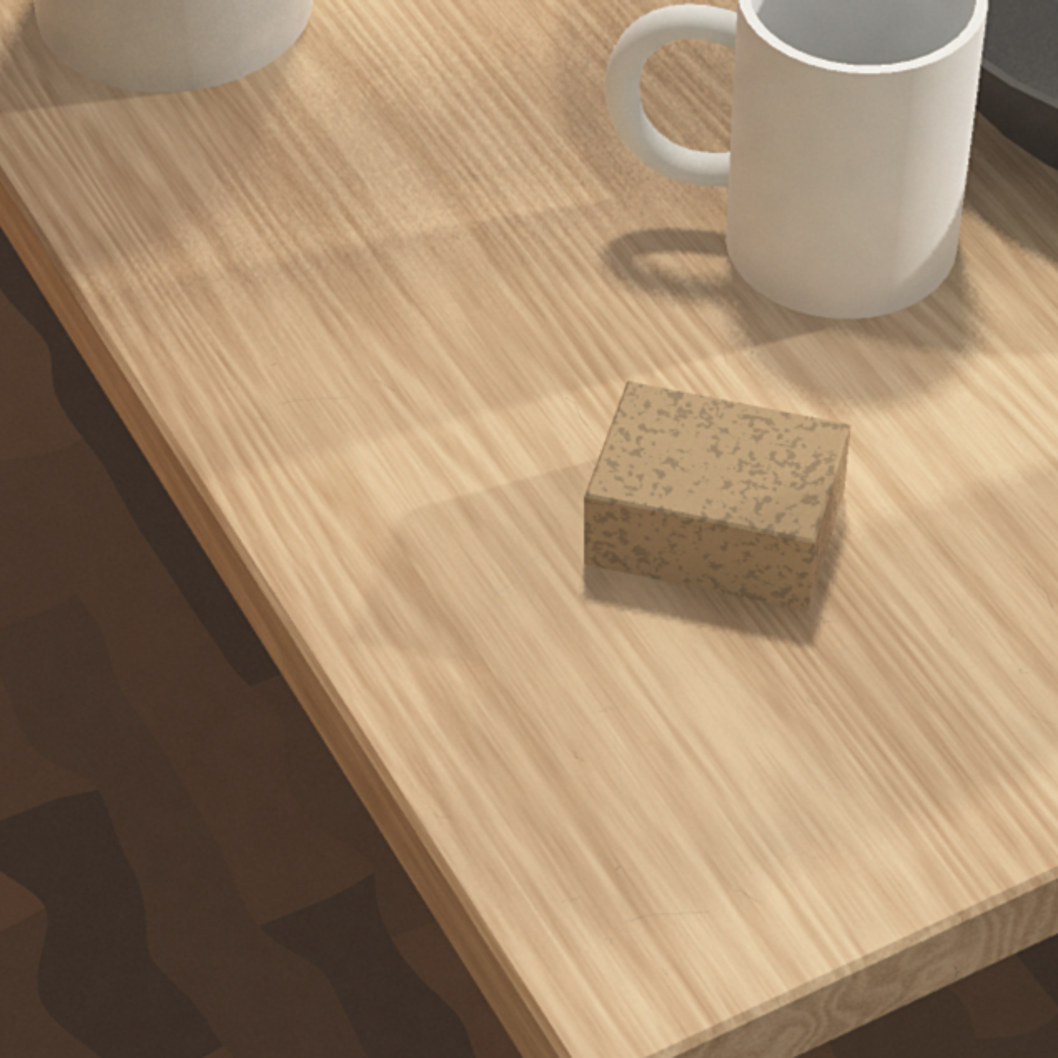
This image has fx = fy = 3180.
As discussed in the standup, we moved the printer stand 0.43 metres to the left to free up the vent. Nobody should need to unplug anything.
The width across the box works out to 0.06 metres.
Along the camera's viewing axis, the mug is 0.87 metres out.
